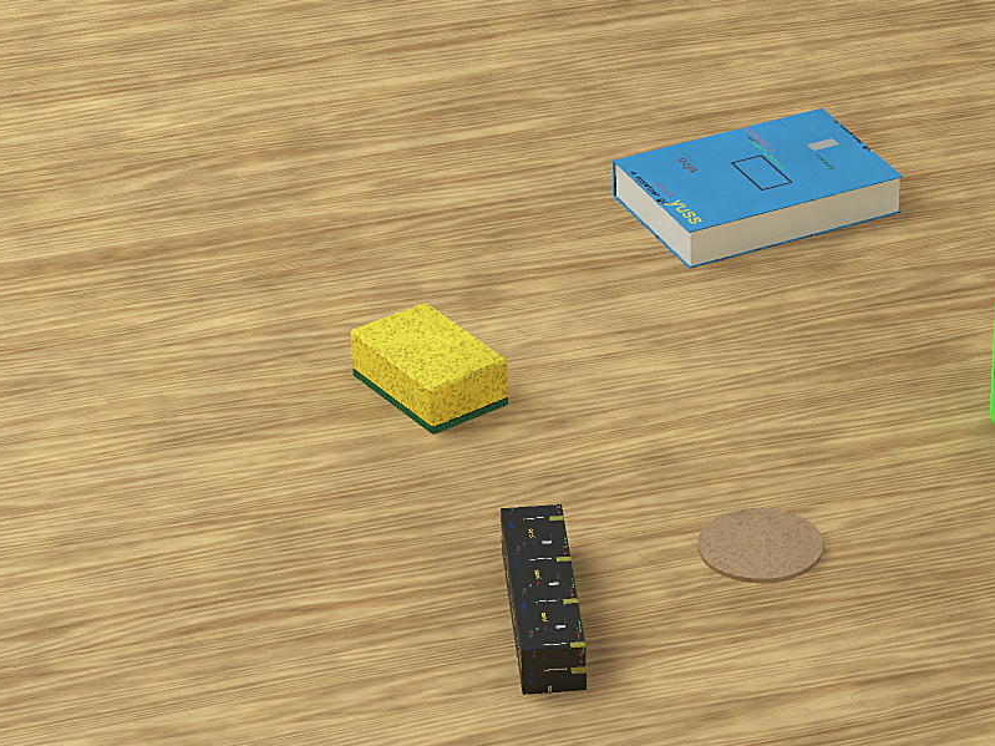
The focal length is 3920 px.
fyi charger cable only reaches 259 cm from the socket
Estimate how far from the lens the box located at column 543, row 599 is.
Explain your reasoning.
Real span ≈ 4.7 cm
Edge pixels: (509, 604), (576, 594)
Span in the image = √((576 − 509)² + (604 − 594)²) = 68 px
Distance from the camera = focal length × real span ÷ span in the image = 3920 × 4.7 ÷ 68 = 270.9 cm
